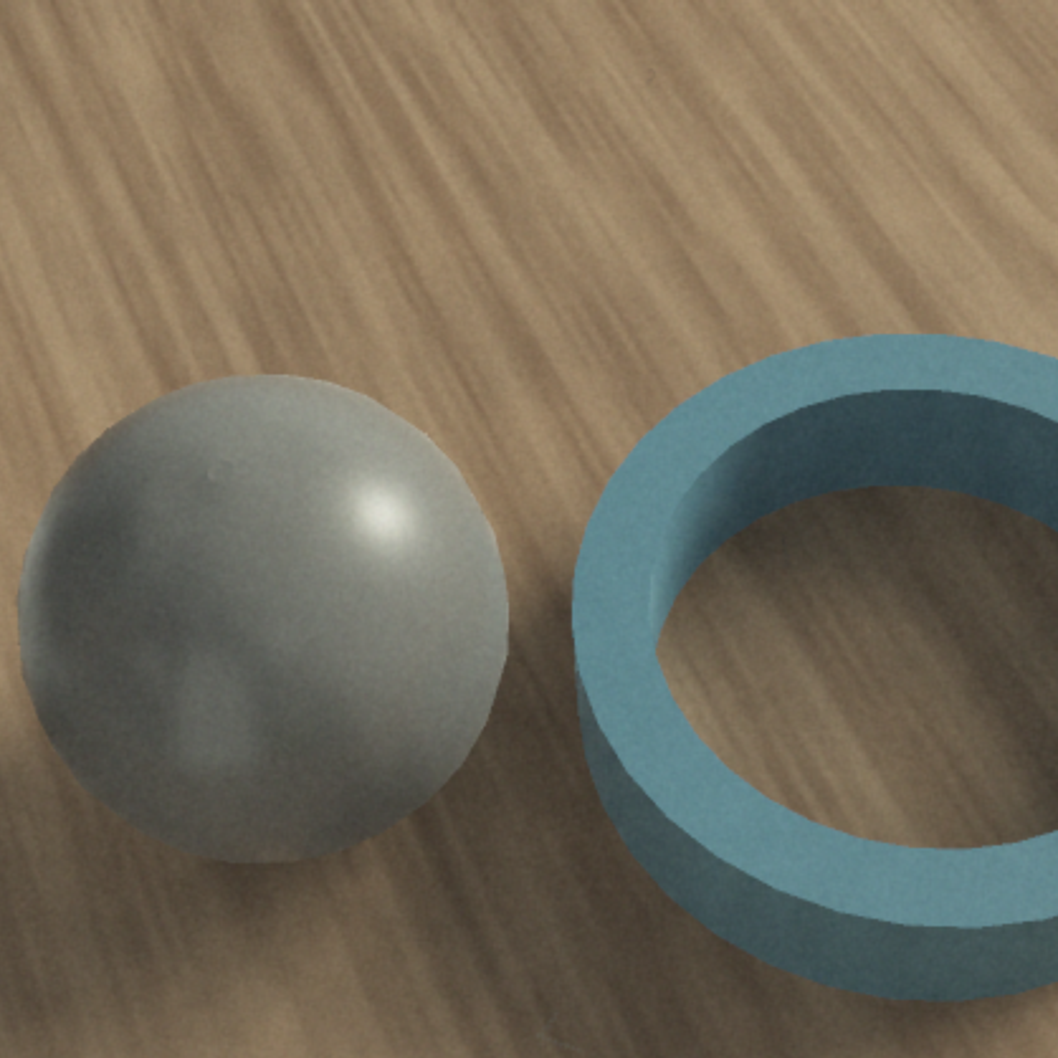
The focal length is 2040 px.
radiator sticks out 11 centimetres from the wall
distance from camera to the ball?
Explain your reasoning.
True size ≈ 6.3 cm
Edge pixels: (18, 618), (507, 618)
Size in the image = 507 - 18 = 489 px
Depth = focal length × true size / size in the image = 2040 × 6.3 / 489 = 26.3 cm
